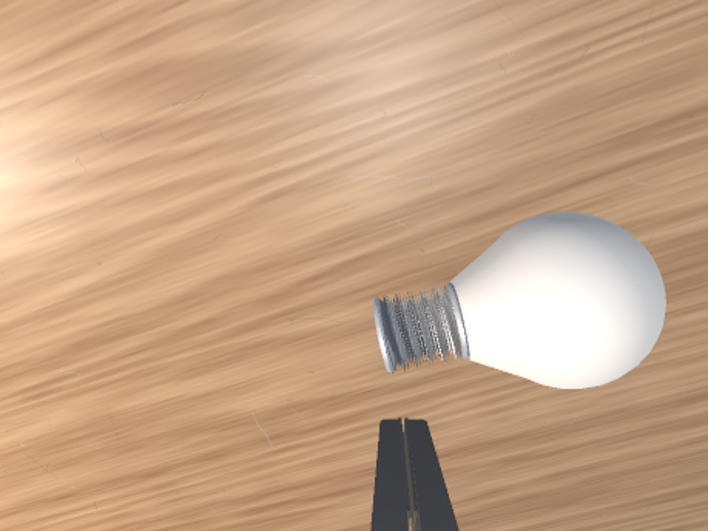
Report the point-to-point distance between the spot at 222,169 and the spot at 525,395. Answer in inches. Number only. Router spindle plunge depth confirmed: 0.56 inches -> 6.1
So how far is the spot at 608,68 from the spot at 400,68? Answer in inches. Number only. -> 2.5
